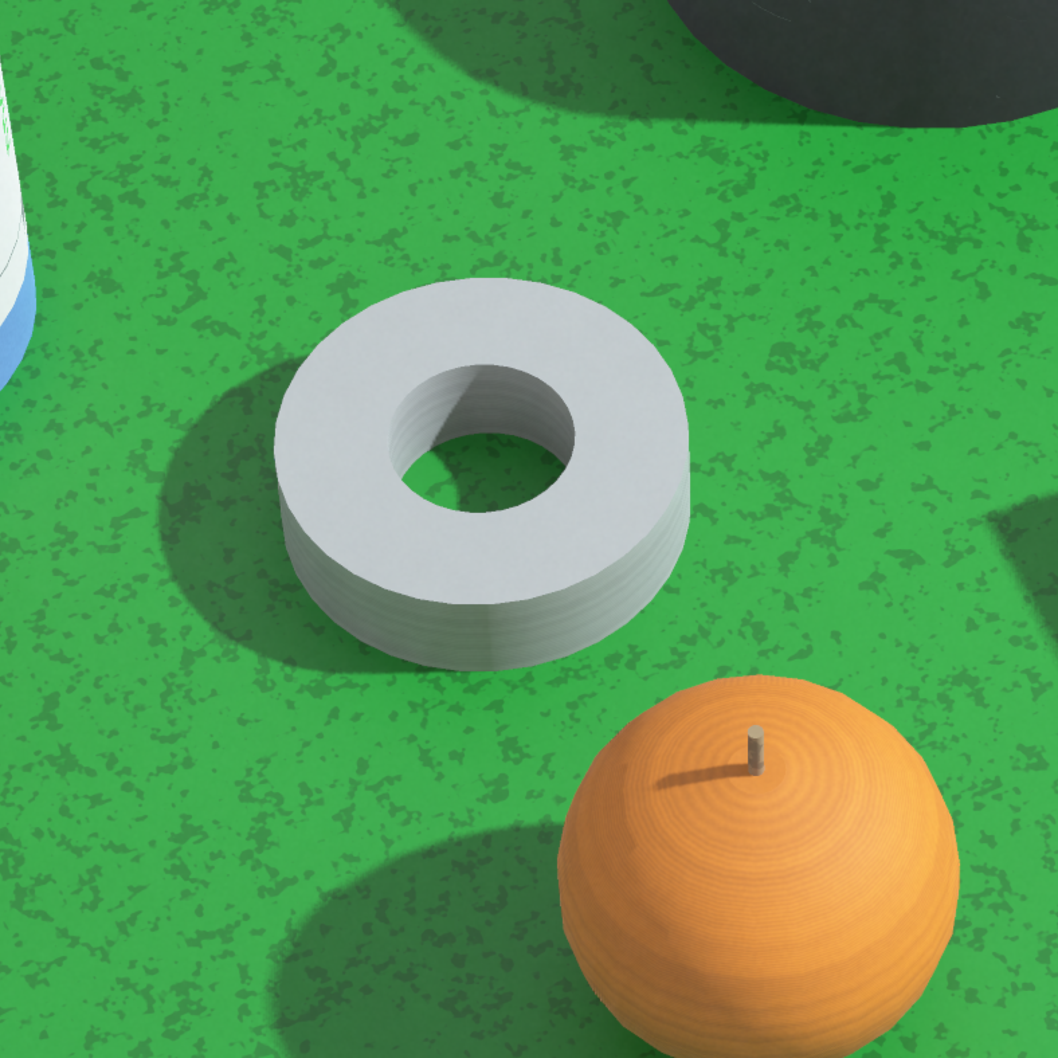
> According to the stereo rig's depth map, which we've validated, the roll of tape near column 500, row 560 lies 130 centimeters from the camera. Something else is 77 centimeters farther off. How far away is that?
207 centimeters
